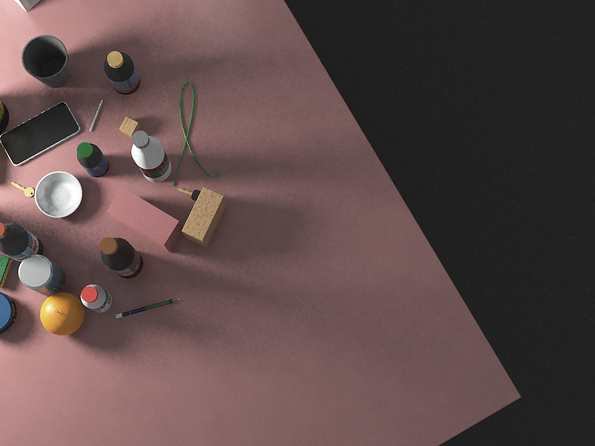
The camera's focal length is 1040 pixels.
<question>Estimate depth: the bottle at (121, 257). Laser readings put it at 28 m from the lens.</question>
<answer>About 1.91 m, going by the photo. Is 28 m a typo?</answer>
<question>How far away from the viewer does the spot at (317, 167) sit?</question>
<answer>2.12 m</answer>
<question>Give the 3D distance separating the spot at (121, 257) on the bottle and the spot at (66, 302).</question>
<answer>0.17 m</answer>
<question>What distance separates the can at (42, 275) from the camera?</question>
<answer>1.95 m</answer>
